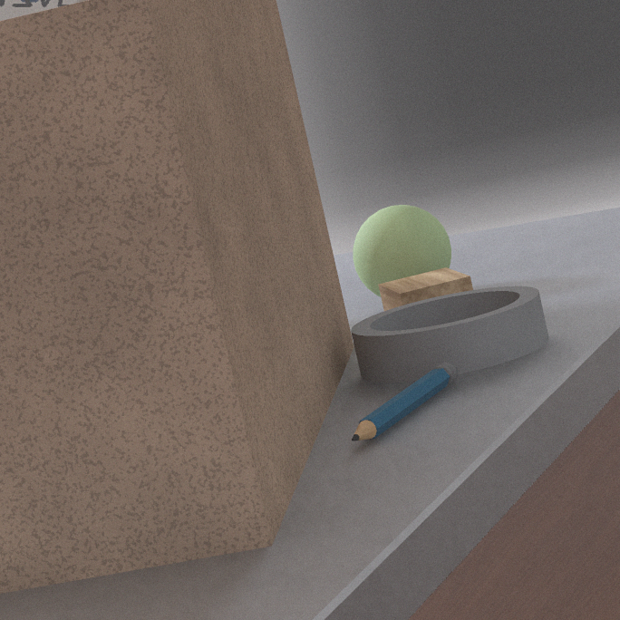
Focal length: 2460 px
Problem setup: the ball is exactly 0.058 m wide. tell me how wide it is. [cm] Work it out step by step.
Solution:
True span: about 5.8 cm (from the question)
So the width is 5.8 cm.
